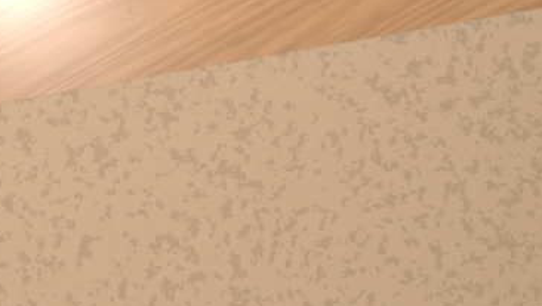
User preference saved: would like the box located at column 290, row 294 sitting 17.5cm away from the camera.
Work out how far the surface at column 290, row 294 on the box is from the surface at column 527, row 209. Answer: Somewhere around 8cm.
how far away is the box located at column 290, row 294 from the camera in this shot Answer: 21cm or so.
